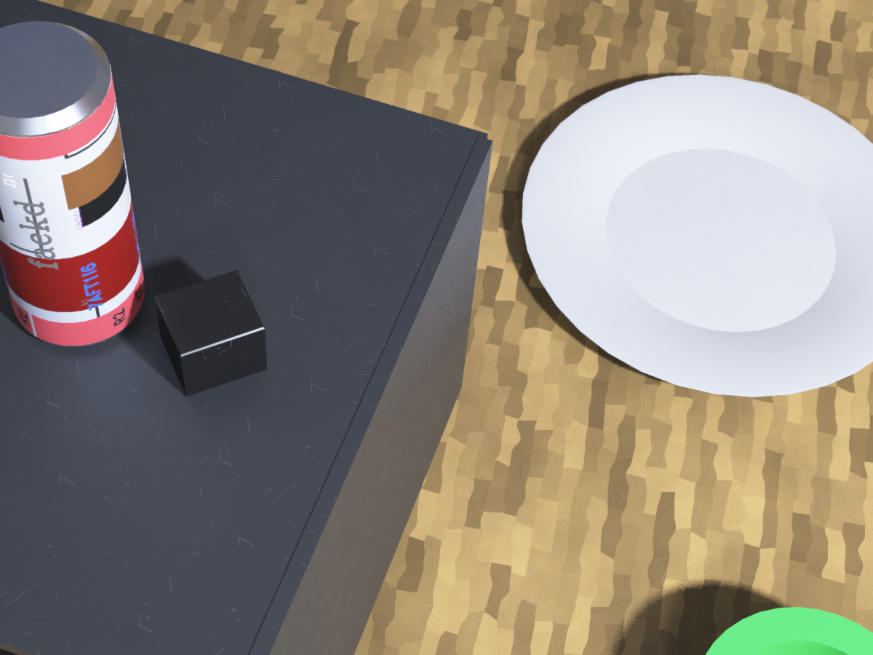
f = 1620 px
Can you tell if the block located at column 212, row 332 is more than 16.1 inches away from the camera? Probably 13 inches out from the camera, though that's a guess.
yes
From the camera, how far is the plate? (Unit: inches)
37.5 inches.
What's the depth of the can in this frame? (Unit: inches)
It's about 22.2 inches away.
